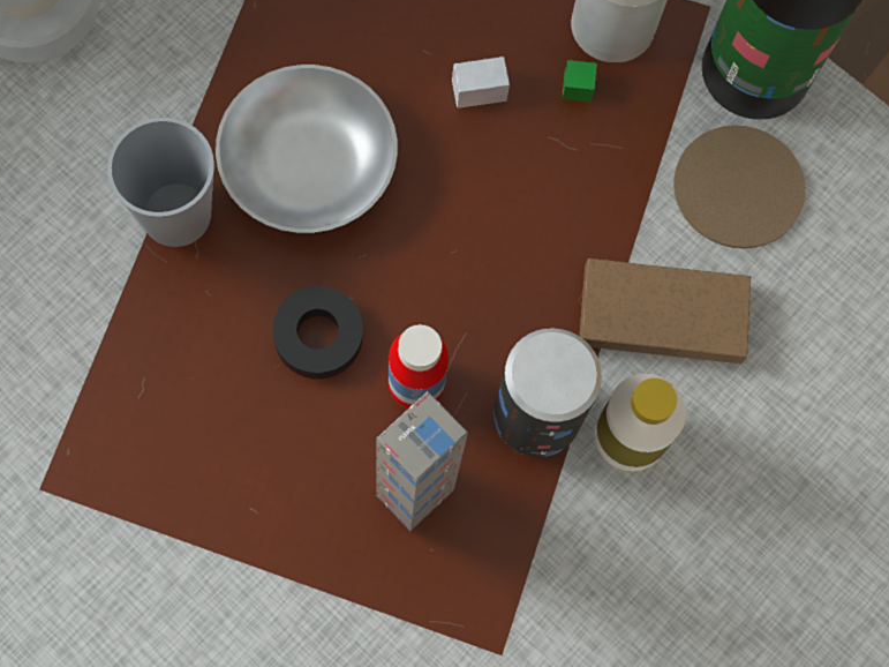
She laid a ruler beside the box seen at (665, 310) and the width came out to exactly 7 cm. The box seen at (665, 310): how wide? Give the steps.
Real size ~ 7.0 cm (from the question)
So the width is 7.0 cm.
